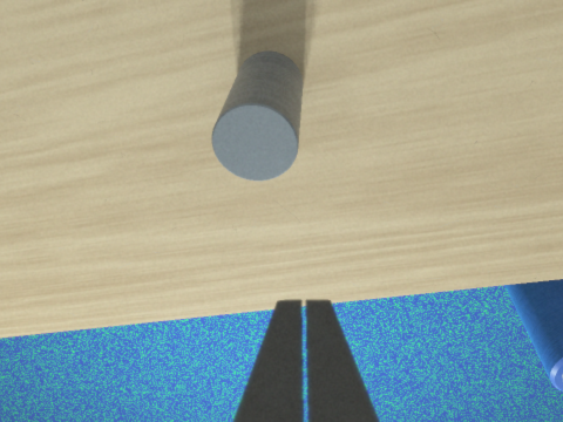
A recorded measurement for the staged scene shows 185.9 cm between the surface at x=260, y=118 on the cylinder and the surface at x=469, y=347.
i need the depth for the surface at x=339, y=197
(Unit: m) 0.31m
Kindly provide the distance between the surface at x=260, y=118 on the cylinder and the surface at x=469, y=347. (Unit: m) 1.859m
